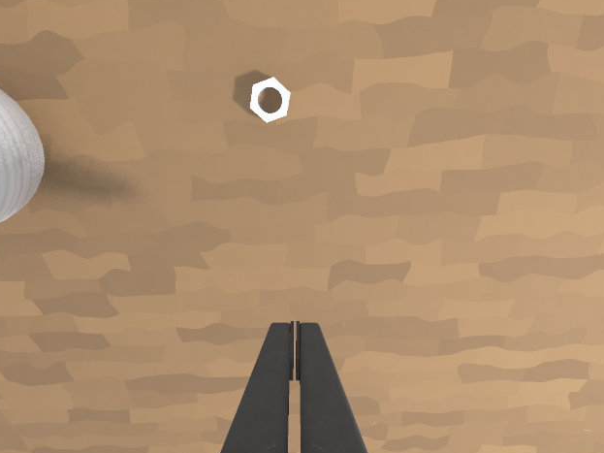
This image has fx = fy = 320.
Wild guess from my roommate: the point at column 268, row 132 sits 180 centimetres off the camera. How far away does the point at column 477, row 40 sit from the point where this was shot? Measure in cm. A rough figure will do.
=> 14
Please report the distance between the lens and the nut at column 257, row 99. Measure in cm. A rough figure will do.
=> 14
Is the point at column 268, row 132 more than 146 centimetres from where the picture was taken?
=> no
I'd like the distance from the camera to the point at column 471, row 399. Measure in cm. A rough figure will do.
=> 22
